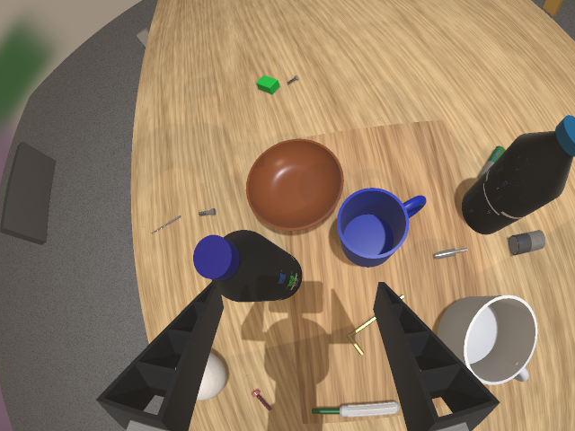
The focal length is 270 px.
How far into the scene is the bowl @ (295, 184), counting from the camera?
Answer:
36 cm.
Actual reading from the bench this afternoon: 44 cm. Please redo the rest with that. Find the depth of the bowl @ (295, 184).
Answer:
44 cm.
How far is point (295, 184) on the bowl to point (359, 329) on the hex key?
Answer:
25 cm.
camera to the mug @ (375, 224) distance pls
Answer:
39 cm.
